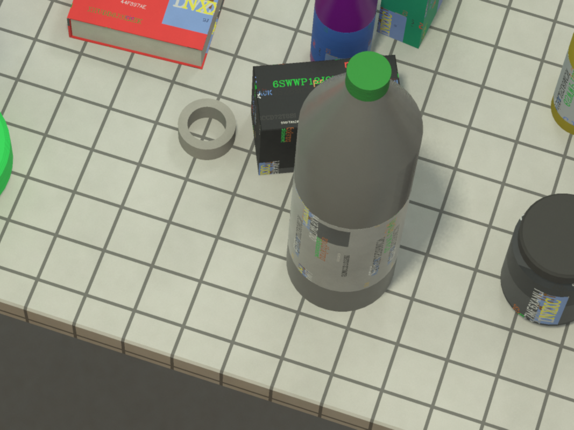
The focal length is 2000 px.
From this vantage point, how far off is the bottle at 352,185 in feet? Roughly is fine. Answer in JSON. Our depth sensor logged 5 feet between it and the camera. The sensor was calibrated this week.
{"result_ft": 5}
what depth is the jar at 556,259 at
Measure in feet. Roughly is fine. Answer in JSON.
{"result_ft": 5}
